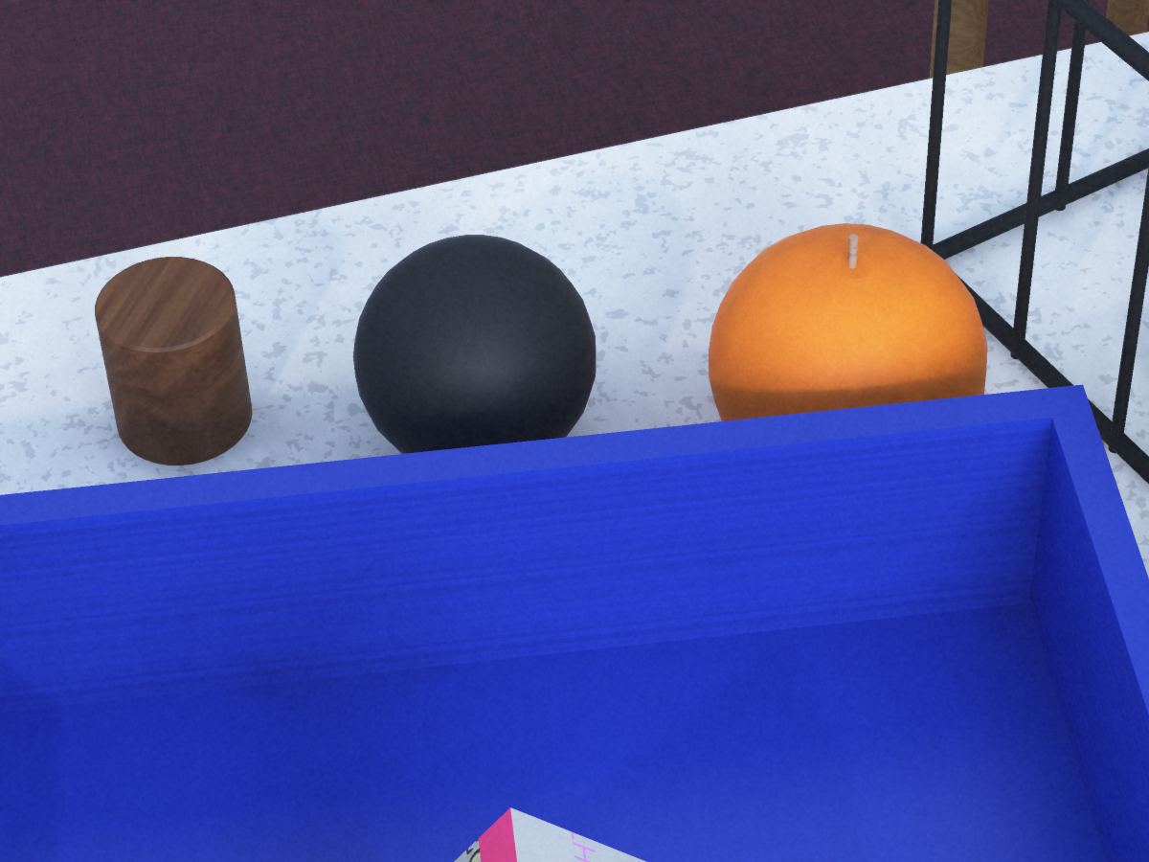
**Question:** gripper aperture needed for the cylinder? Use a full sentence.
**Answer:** The cylinder measures 39 millimetres across.

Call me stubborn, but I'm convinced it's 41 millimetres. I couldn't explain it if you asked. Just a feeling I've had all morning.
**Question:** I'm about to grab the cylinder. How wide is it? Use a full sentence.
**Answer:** The physical width of the cylinder comes out to 39 millimetres.

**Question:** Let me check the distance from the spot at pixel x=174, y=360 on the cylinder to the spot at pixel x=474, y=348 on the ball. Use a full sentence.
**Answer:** The 3D distance between the spot at pixel x=174, y=360 on the cylinder and the spot at pixel x=474, y=348 on the ball comes to 89 millimetres.

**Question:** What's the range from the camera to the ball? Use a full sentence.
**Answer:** The ball has a depth from the camera of 799 millimetres.

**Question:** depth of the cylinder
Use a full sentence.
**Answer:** The distance between the lens and the cylinder is 824 millimetres.

